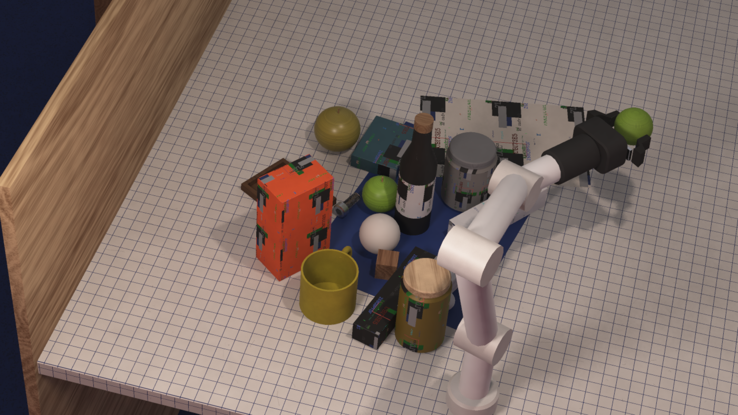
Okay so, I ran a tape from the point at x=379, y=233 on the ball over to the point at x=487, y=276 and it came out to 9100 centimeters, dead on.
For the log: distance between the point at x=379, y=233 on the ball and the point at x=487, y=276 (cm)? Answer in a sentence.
Roughly 52 centimeters. The 9100 centimeters figure must have the wrong number or unit.
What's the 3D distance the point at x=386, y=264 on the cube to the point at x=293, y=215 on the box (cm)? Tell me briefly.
approx 18 centimeters
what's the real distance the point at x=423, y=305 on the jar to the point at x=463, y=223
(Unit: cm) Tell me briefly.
27 centimeters or so.
